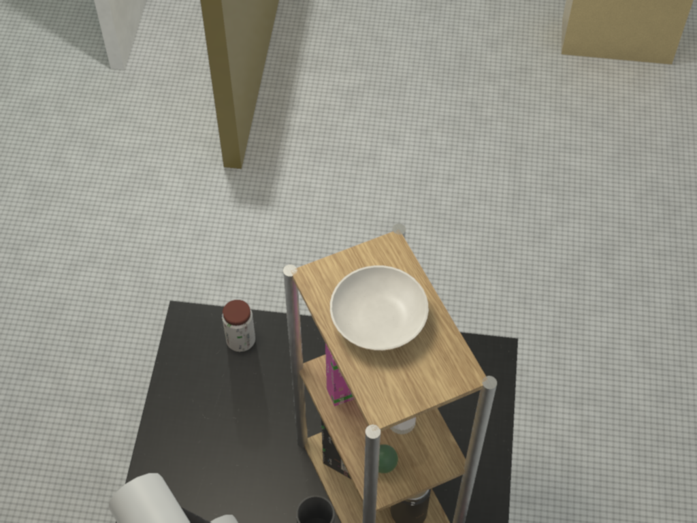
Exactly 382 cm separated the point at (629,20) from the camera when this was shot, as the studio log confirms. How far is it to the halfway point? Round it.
191 cm
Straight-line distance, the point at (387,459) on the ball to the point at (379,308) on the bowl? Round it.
30 cm
